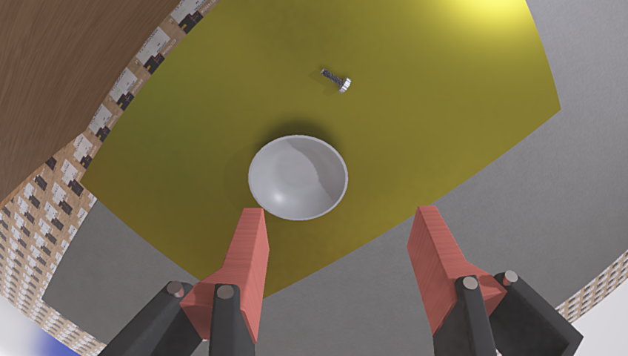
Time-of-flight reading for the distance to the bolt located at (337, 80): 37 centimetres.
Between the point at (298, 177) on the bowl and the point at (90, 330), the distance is 101 centimetres.
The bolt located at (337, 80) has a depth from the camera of 37 centimetres.
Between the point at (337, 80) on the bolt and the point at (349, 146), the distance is 11 centimetres.
